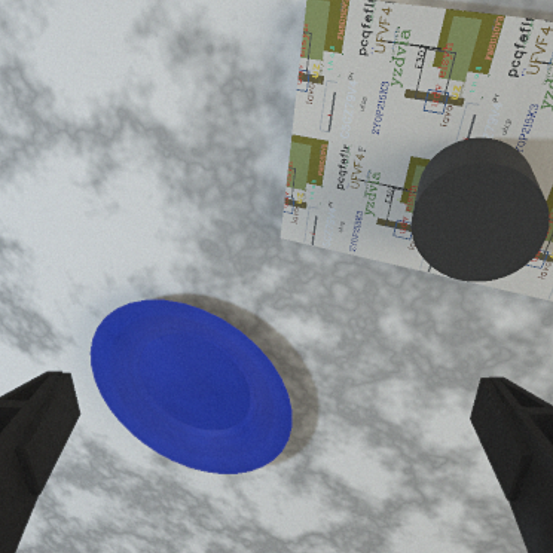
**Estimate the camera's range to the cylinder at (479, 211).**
20.2 cm

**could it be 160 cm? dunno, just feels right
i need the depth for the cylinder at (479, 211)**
20.2 cm

